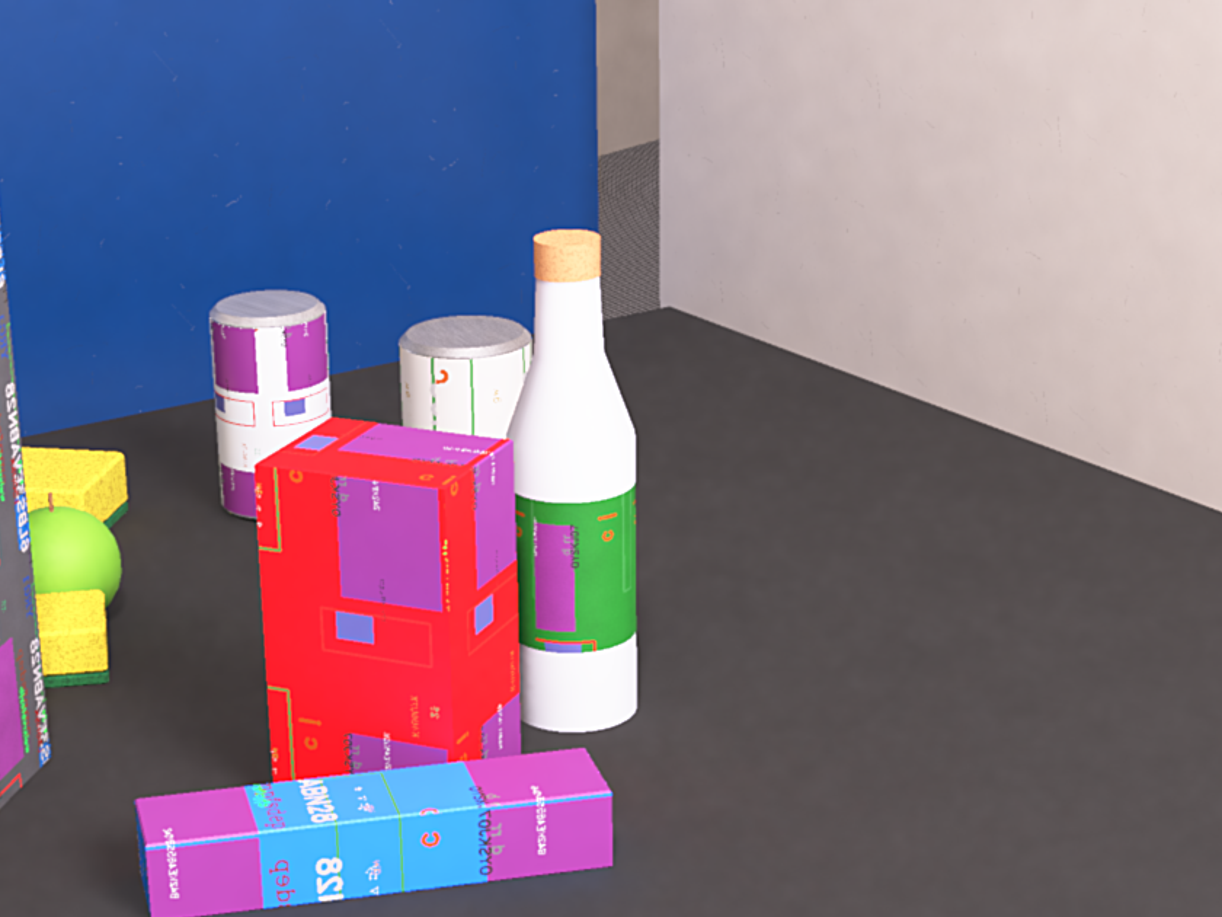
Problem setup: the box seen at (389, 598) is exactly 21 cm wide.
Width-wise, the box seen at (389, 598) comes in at 21 cm.
